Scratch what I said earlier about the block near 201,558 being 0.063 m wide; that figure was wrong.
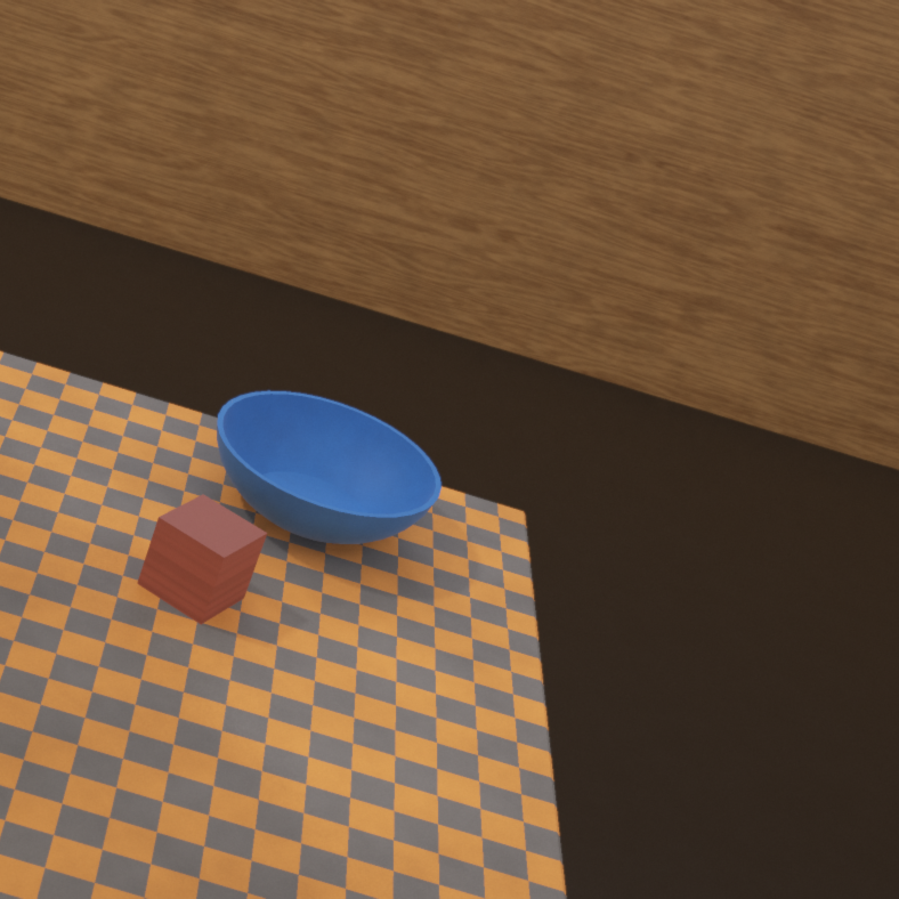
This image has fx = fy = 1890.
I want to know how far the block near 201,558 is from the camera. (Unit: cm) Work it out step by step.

True size ≈ 5.3 cm
Opposite edges: (154, 530), (247, 587)
Size in the image = √((247 - 154)² + (587 - 530)²) = 109 px
Depth = focal length × true size / size in the image = 1890 × 5.3 / 109 = 91.9 cm
